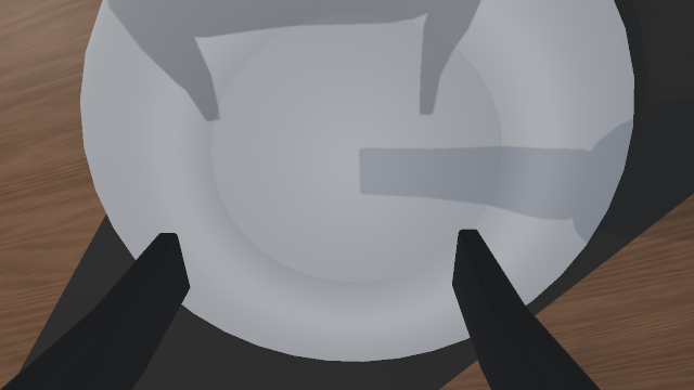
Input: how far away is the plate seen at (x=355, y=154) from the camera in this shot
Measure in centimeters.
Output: 17.5 cm
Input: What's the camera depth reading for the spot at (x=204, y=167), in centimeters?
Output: 17.6 cm
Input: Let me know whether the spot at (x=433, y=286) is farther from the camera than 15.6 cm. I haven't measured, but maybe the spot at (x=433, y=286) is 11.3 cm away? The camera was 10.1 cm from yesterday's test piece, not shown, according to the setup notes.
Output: yep
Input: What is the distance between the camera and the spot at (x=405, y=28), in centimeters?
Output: 15.1 cm
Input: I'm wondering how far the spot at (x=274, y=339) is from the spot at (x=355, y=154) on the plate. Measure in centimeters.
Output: 10.9 cm
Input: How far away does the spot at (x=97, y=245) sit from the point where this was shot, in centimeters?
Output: 20.1 cm
